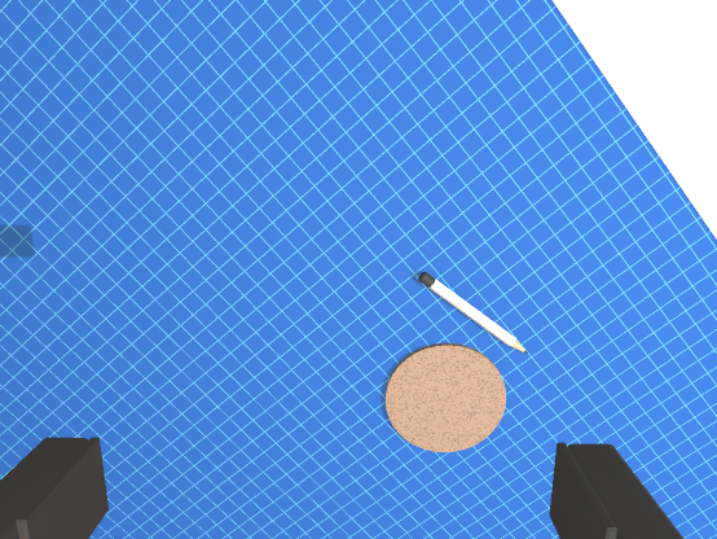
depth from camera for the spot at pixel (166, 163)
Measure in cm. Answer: about 37.6 centimetres
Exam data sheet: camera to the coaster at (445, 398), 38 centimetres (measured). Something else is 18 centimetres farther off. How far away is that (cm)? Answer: 56 centimetres
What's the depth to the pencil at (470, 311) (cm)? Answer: about 35.7 centimetres
